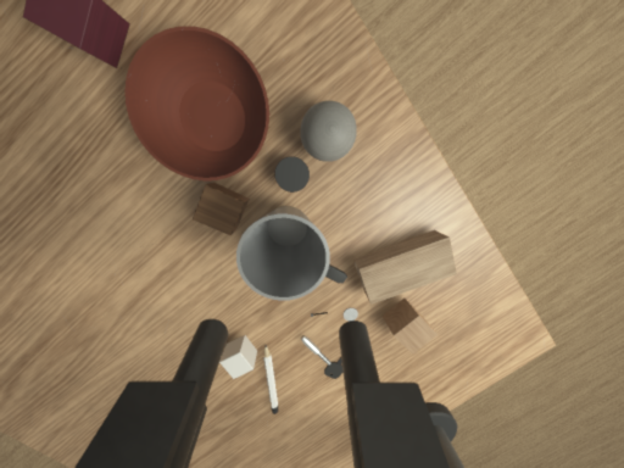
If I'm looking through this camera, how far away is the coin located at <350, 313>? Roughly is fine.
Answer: 0.33 m
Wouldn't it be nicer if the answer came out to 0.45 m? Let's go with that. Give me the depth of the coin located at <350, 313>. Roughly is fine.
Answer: 0.33 m
